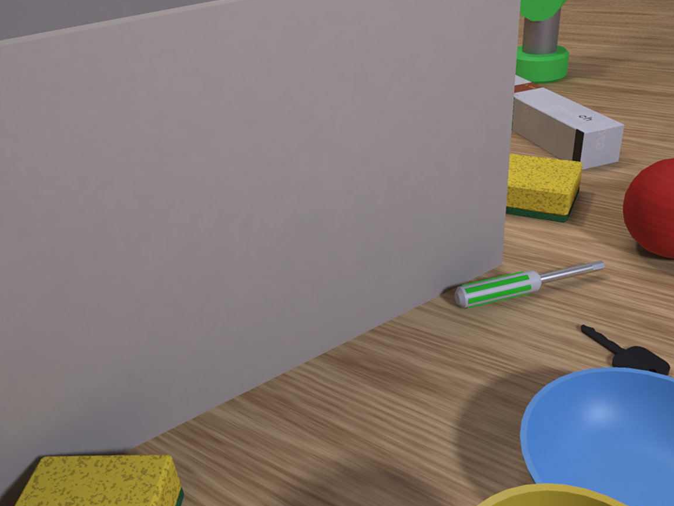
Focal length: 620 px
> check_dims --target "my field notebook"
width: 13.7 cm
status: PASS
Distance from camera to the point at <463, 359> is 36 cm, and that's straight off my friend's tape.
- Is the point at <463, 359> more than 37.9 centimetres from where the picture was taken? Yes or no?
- no
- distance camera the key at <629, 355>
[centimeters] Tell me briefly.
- That's 34.7 centimetres.
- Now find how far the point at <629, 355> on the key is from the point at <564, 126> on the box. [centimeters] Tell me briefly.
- It comes to 27.8 centimetres.
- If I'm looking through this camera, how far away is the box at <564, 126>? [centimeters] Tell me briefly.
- 56 centimetres.
